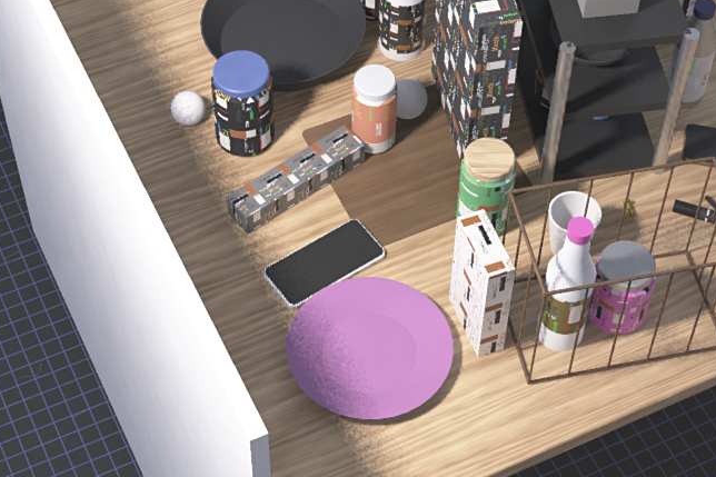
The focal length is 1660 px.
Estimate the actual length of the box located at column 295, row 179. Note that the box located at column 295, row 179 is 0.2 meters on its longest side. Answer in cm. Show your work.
Real span = 20.0 cm, as given
There's nothing to calculate: the length is 20.0 cm.
